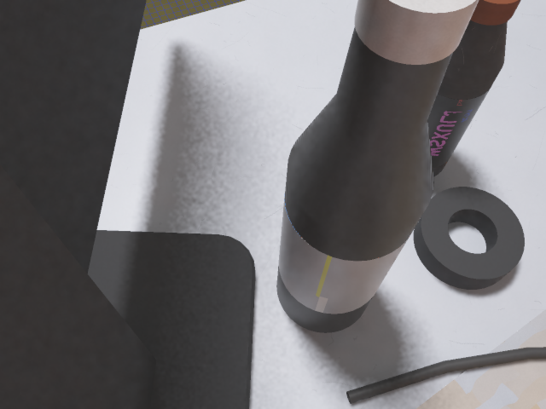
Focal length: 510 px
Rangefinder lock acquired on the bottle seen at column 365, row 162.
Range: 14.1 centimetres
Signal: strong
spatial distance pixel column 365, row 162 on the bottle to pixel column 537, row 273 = 18.5 centimetres
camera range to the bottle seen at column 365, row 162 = 14.1 centimetres
